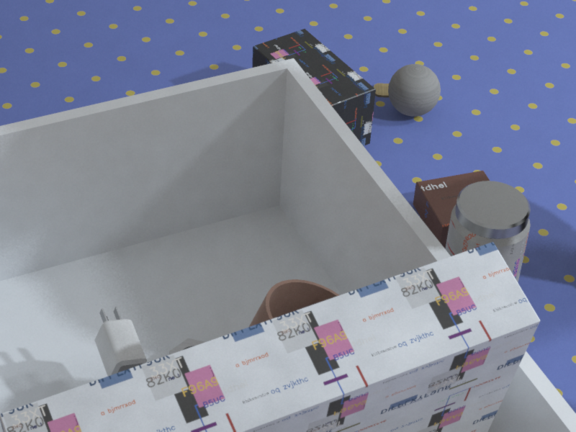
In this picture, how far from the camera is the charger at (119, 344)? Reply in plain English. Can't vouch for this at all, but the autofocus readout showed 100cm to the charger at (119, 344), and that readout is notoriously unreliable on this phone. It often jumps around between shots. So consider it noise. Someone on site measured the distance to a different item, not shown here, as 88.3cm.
Roughly 111.1cm.
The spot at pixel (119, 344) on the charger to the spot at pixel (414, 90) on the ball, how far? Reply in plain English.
That's roughly 49.1cm.
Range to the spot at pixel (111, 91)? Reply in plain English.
Approximately 148.9cm.
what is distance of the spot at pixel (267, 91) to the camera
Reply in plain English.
It's about 125.2cm away.
